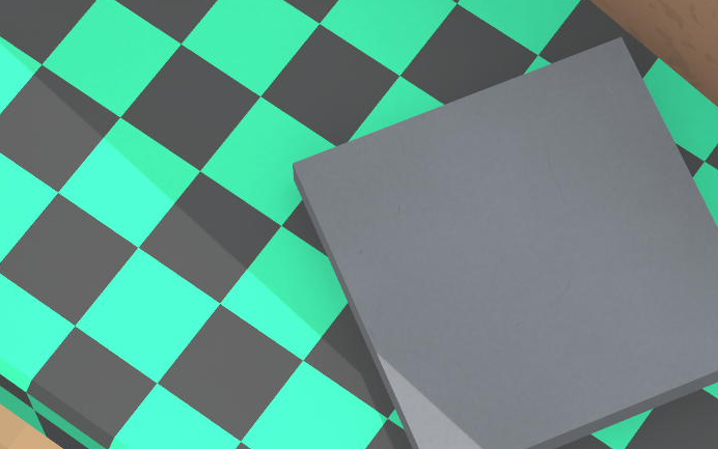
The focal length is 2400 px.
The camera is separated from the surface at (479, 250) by 0.406m.
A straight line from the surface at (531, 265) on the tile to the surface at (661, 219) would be 0.024m long.
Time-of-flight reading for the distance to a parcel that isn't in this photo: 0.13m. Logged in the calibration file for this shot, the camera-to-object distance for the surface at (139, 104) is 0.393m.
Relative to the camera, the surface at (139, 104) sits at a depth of 0.393m.
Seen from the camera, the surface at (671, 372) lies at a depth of 0.368m.
